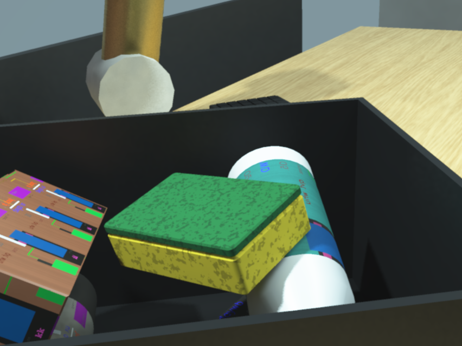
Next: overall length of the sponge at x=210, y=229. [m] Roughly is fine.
0.12
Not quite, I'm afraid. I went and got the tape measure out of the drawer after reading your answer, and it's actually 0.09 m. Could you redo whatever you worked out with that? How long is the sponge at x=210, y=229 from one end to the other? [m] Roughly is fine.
0.09
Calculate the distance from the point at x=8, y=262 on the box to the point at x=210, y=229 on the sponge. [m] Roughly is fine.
0.08
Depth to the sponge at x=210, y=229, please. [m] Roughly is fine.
0.27
